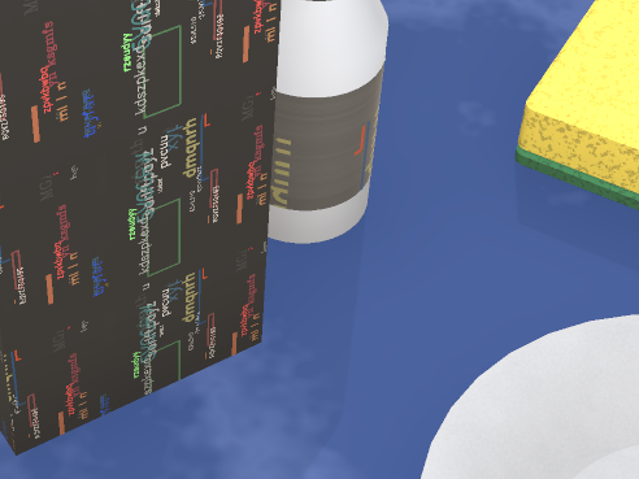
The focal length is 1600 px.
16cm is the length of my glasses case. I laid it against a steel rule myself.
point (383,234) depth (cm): 51.7
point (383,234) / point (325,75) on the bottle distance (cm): 7.4
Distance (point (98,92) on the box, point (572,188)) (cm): 21.4
